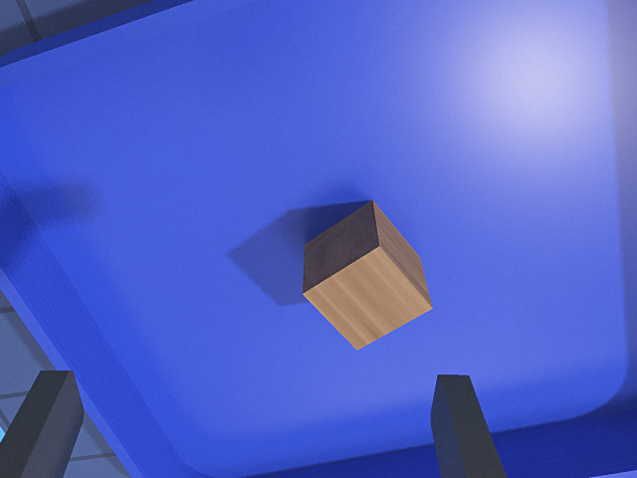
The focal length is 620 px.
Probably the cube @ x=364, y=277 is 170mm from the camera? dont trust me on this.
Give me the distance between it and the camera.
228mm

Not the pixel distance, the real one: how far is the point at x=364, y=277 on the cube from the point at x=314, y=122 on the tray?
61mm

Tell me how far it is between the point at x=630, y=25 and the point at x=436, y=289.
124mm

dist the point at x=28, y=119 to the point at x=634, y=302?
265mm

